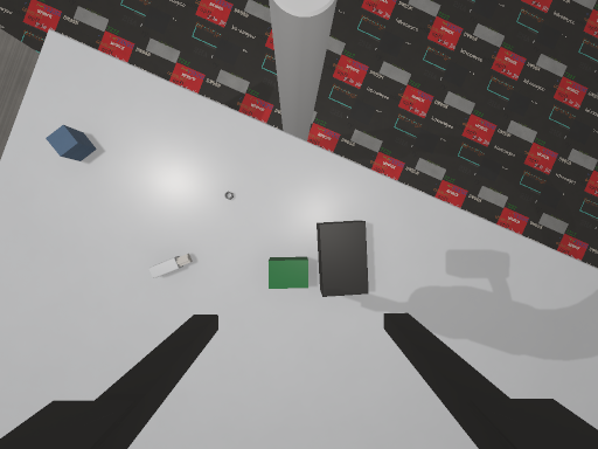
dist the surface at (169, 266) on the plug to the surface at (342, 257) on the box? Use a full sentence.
Measured in 3D, the distance from the surface at (169, 266) on the plug to the surface at (342, 257) on the box is 220 mm.
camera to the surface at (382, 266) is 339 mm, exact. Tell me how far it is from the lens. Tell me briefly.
The surface at (382, 266) sits 339 mm from the camera.
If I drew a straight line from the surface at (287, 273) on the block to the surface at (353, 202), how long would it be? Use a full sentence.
Between the surface at (287, 273) on the block and the surface at (353, 202), the distance is 136 mm.
